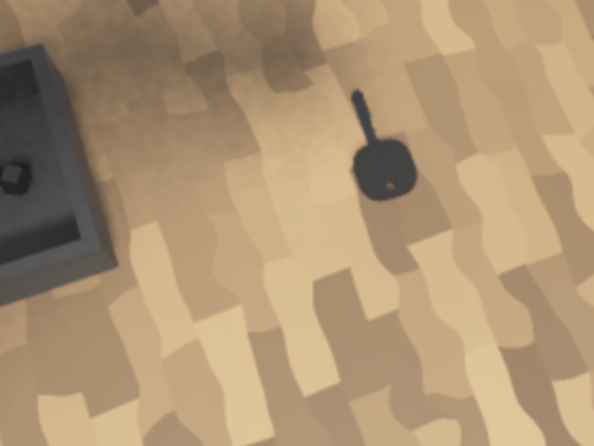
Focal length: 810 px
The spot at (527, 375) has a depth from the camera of 338 mm.
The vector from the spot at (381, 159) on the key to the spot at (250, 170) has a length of 59 mm.
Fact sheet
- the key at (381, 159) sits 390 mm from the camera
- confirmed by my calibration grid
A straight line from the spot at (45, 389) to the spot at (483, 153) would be 226 mm long.
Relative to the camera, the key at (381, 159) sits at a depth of 390 mm.
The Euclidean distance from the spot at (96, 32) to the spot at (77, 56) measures 15 mm.
